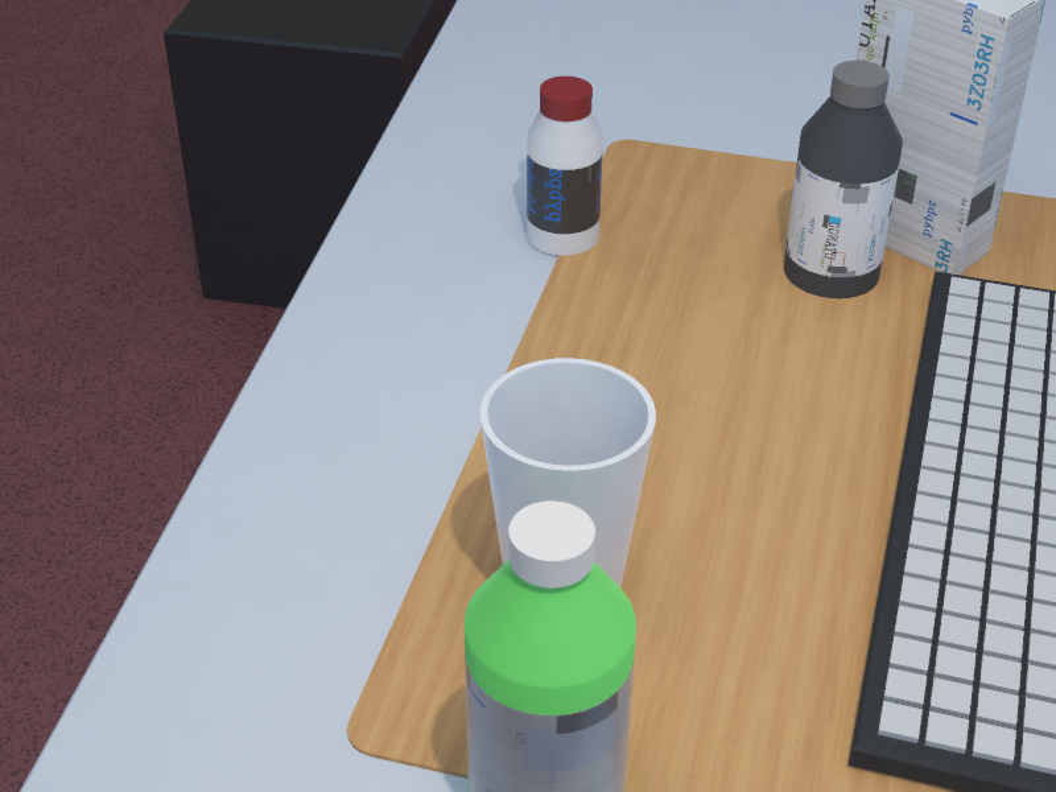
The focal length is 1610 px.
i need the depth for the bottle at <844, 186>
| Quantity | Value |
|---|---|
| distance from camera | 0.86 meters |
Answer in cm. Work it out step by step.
Distance ≈ 86.0 cm (from the question)
So the depth is 86.0 cm.
